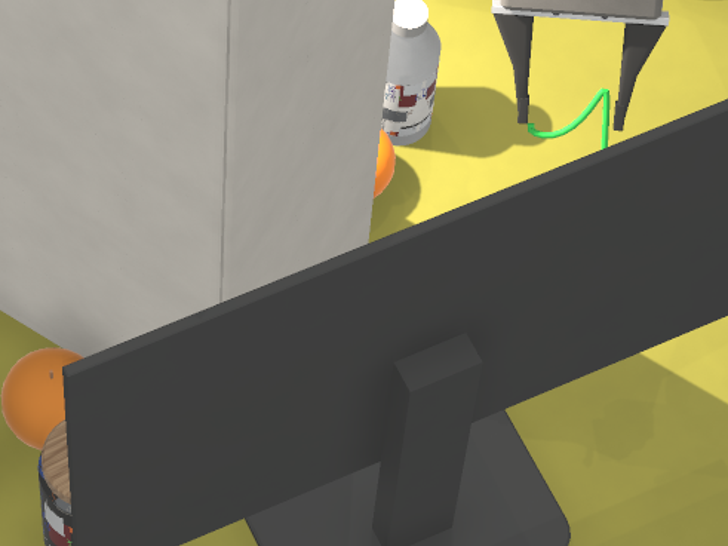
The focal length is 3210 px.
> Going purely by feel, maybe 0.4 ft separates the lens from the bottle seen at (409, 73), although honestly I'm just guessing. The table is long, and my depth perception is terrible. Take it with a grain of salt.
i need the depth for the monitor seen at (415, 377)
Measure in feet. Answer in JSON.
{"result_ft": 7.1}
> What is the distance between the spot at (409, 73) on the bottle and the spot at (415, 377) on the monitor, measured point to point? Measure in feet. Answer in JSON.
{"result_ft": 1.3}
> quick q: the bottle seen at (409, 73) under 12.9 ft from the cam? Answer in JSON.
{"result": true}
